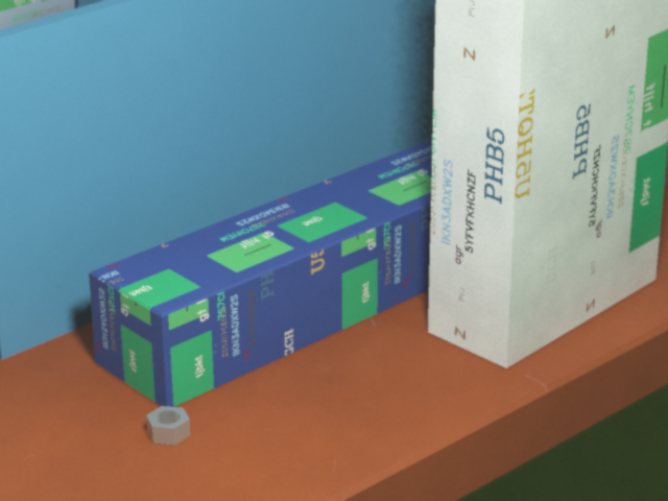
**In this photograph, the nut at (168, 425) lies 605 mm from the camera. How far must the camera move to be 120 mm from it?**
485 mm

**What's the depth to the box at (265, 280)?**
about 636 mm

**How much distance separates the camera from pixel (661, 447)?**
about 1466 mm

